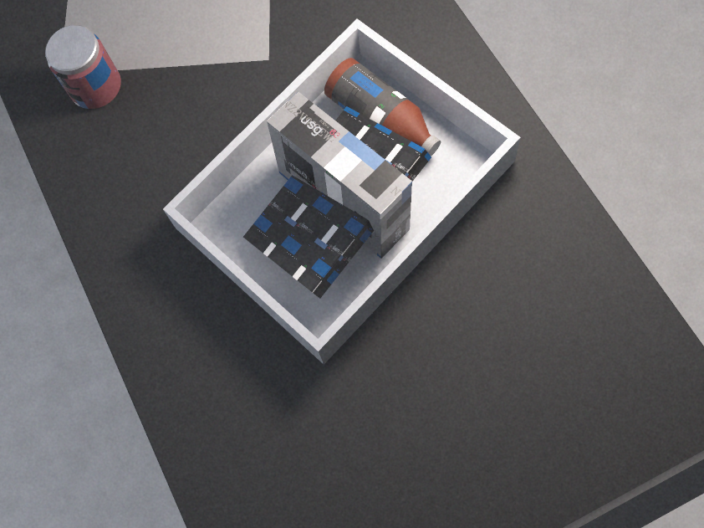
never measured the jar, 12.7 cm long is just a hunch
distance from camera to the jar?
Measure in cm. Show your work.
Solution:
Actual span ≈ 13.2 cm
Edge pixels: (59, 30), (107, 103)
Apparent span = sqrt((107 - 59)^2 + (103 - 30)^2) = 87 px
Focal length ≈ 930 px
Distance = focal length * actual span / apparent span = 930 * 13.2 / 87 = 141.1 cm
